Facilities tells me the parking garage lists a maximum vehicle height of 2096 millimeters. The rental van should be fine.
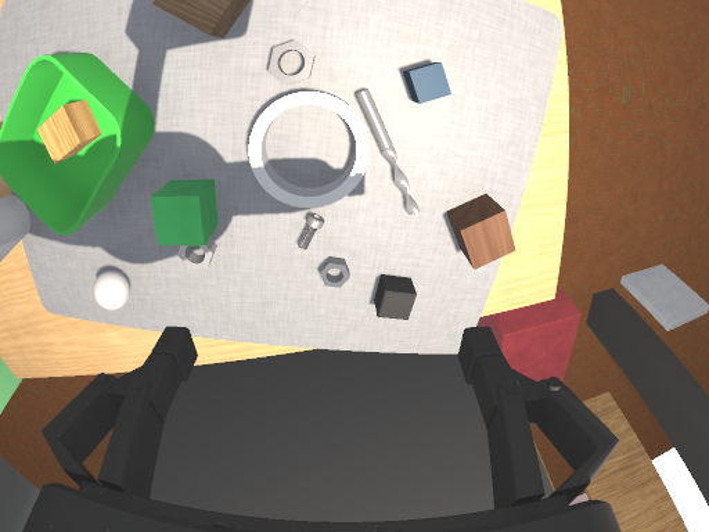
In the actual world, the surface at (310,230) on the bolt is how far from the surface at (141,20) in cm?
24.8 cm

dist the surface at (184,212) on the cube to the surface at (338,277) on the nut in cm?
15.9 cm

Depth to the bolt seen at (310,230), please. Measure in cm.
32.1 cm

